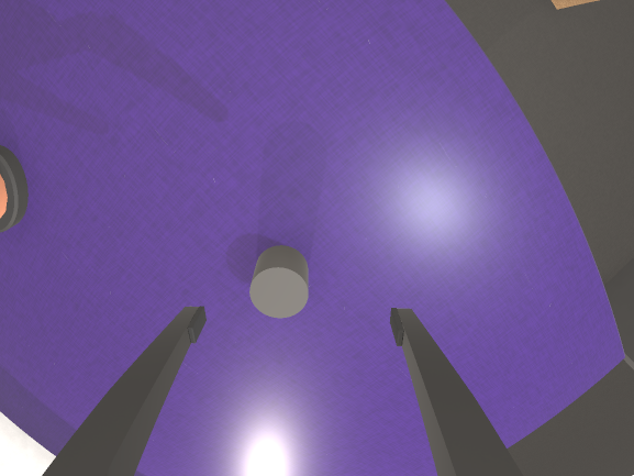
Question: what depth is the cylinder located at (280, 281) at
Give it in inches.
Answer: Roughly 11.4 inches.

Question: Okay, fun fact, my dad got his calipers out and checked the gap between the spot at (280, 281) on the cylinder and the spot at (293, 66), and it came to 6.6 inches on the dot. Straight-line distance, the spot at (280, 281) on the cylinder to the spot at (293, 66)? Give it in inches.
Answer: 6.6 inches.

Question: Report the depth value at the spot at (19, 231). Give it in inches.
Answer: Roughly 12.2 inches.

